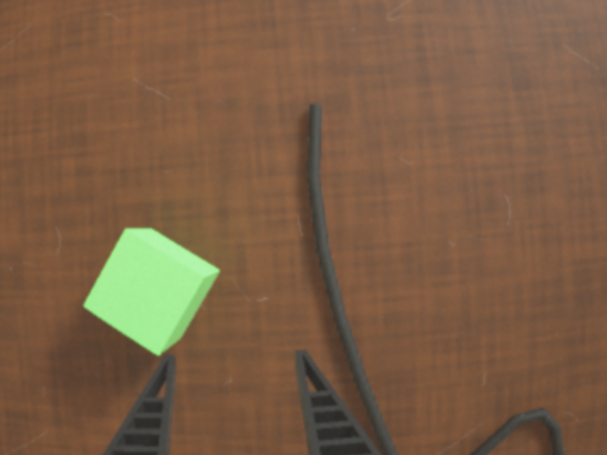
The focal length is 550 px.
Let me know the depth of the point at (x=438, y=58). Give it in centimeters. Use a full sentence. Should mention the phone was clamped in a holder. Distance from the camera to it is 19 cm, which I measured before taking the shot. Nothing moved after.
In camera coordinates, the point at (x=438, y=58) has a depth of 19 cm.
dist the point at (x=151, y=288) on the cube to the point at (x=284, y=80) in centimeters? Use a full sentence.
Taking depth into account, the point at (x=151, y=288) on the cube and the point at (x=284, y=80) are 8.6 cm apart.
